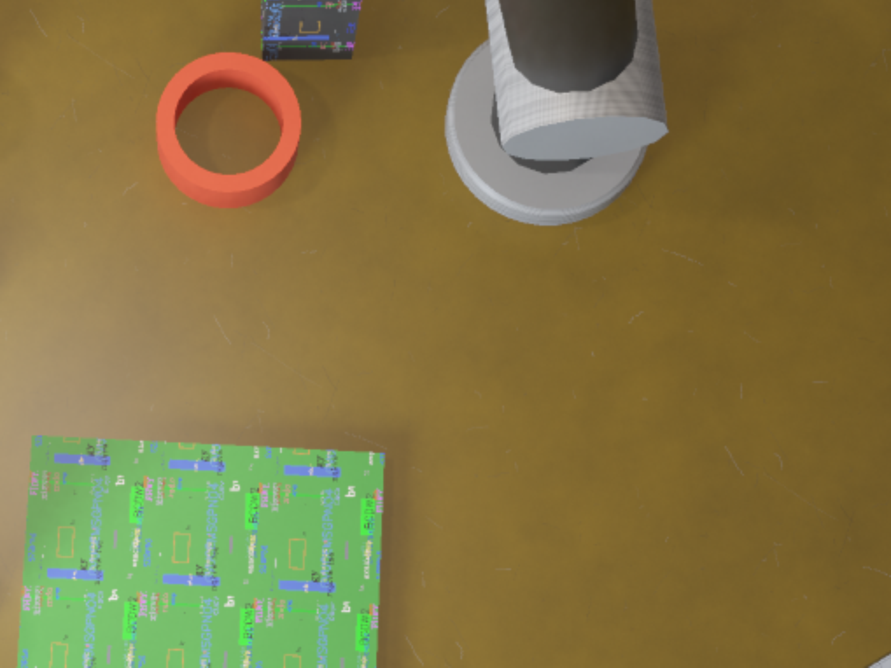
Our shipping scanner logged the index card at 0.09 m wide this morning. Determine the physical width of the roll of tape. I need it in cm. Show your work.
Distance from the camera ~ 240.5 cm
Endpoints: (158, 130), (300, 130)
Span in the image = 300 - 158 = 142 px
Focal length ~ 3470 px
Real span = distance from the camera * span in the image / focal length = 240.5 * 142 / 3470 = 9.8 cm
